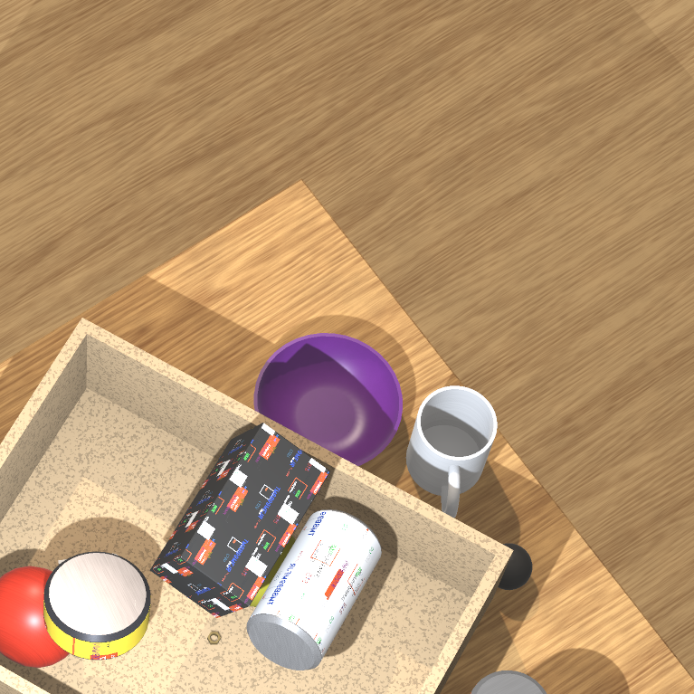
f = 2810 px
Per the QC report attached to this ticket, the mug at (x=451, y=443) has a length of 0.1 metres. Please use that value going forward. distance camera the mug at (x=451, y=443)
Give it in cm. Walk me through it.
Actual size: about 10.0 cm, as given
Opposite edges: (431, 492), (469, 388)
Size in the image = sqrt((469 - 431)^2 + (492 - 388)^2) = 111 px
Distance = focal length * actual size / size in the image = 2810 * 10.0 / 111 = 253.2 cm
